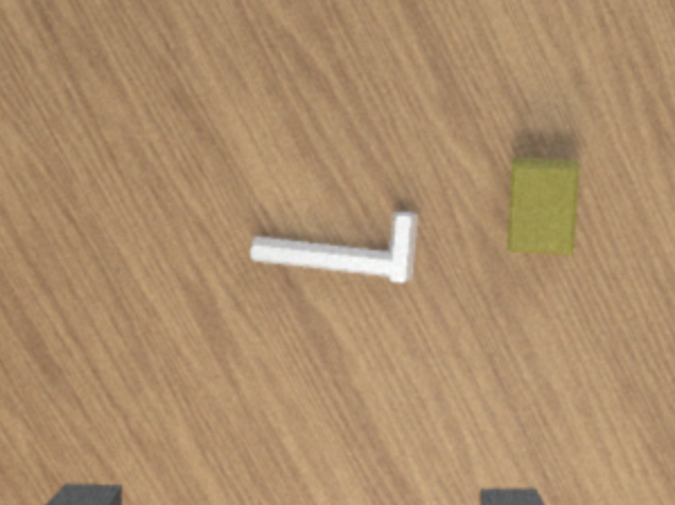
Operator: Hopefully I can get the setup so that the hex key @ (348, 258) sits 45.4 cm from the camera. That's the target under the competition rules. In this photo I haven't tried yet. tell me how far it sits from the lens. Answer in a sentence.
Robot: The distance from the camera to the hex key @ (348, 258) is 32.9 cm.
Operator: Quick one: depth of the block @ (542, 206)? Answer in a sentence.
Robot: The camera is separated from the block @ (542, 206) by 30.1 cm.
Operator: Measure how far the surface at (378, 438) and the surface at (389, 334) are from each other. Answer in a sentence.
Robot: A string stretched from the surface at (378, 438) to the surface at (389, 334) would measure 4.3 cm.
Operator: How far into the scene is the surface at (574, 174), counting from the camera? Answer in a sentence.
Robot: The range from the camera to the surface at (574, 174) is 29.7 cm.
